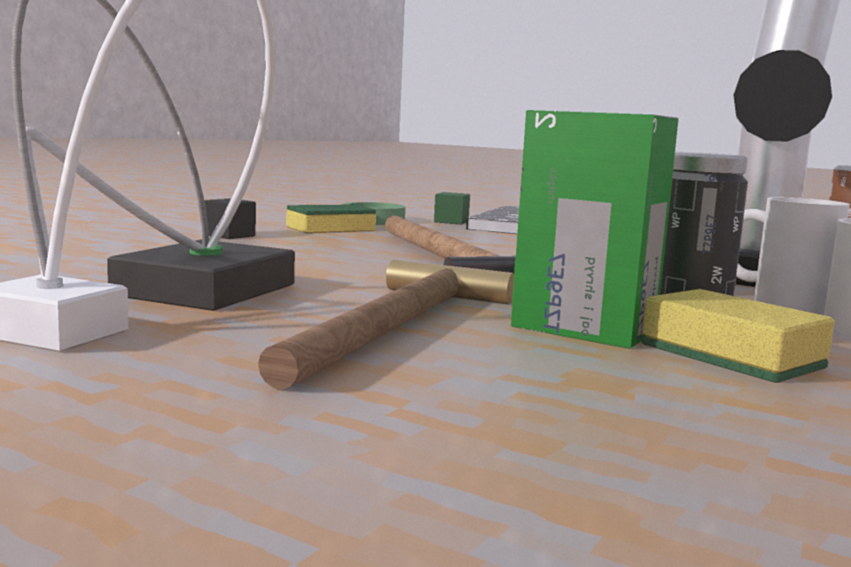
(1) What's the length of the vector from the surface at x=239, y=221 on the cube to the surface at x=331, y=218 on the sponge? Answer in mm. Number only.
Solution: 133
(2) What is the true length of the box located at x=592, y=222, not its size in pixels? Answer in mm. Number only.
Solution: 160
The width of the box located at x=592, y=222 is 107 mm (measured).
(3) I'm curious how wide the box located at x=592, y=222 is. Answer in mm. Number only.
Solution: 107
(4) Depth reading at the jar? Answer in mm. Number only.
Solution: 628
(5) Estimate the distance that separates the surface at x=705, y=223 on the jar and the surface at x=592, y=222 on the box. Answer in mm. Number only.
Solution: 118
